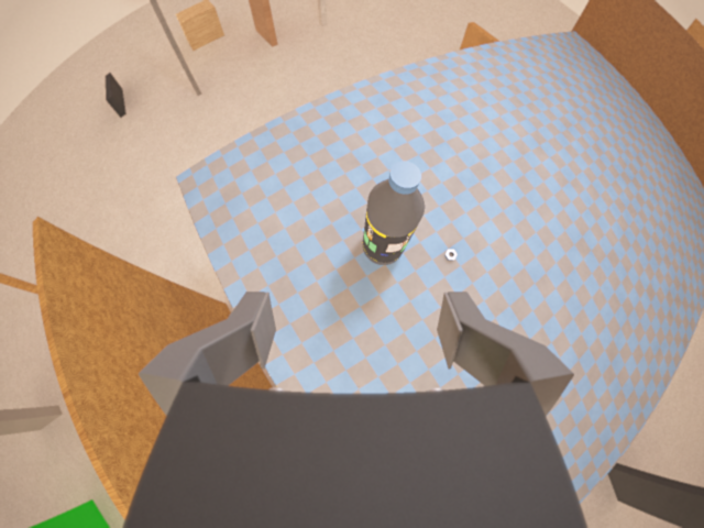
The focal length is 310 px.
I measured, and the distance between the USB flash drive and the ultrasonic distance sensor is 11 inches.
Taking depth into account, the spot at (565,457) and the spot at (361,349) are 17 inches apart.
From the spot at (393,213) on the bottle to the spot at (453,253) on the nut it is 8 inches.
